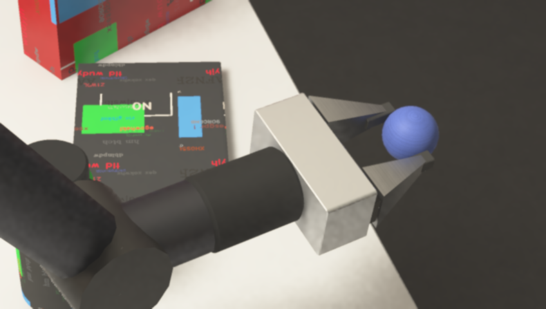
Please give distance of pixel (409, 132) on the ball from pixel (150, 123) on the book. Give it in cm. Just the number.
33.3

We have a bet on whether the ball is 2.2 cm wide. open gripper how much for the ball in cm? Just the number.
3.8

